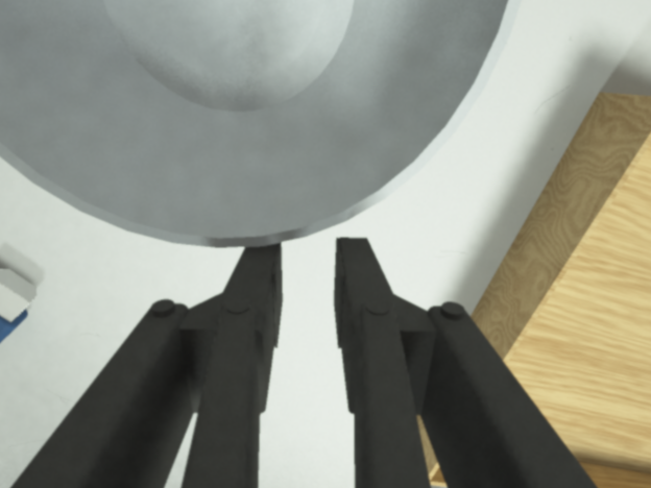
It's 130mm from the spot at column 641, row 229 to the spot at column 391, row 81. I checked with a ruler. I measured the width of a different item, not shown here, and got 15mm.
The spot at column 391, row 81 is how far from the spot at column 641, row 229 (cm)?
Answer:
13
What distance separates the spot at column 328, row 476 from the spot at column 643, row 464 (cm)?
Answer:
18.6
